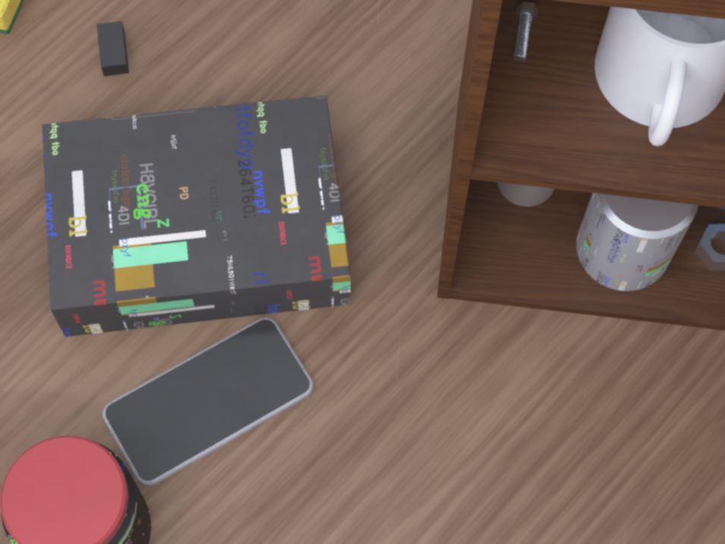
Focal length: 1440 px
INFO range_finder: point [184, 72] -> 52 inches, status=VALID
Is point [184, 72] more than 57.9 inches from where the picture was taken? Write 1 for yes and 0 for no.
0
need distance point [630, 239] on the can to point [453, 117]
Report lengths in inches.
Roughly 9.6 inches
